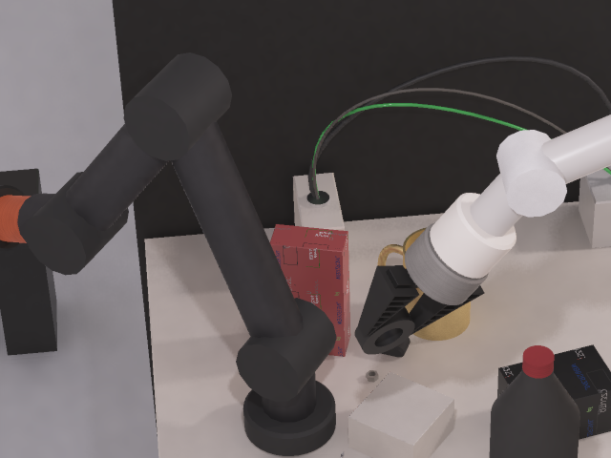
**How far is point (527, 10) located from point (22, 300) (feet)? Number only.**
5

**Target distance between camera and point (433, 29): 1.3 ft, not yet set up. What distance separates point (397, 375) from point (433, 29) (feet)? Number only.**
1.4

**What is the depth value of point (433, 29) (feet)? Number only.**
8.4

